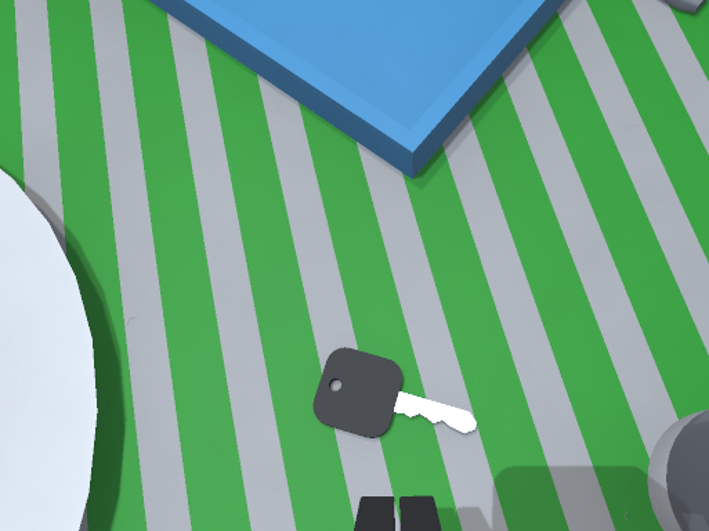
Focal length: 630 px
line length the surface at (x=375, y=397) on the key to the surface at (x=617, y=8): 18.4 centimeters
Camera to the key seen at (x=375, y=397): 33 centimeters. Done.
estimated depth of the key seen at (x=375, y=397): 33 centimeters
